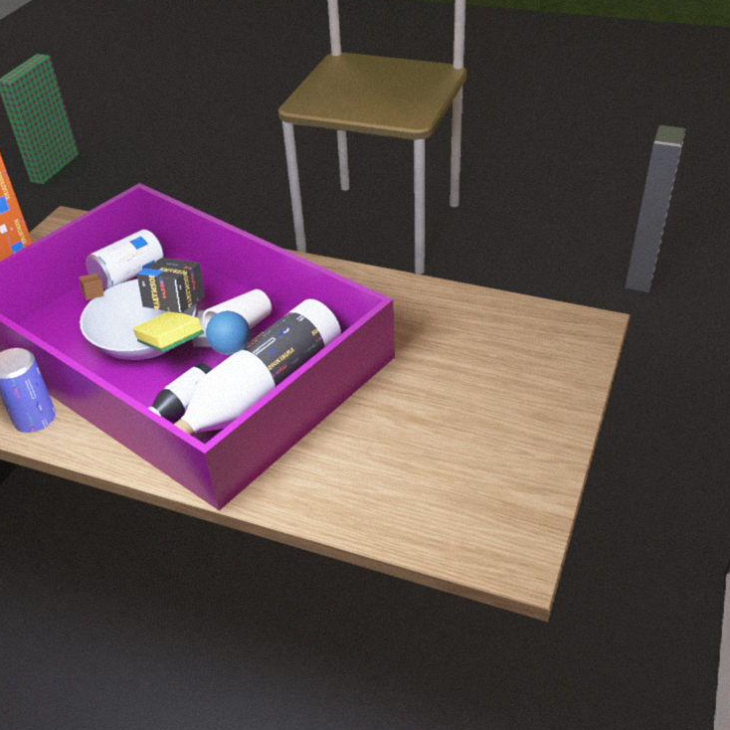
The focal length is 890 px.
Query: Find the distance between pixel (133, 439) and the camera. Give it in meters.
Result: 1.29
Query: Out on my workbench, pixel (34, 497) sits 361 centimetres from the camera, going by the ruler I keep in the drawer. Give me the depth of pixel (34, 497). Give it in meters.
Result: 3.61
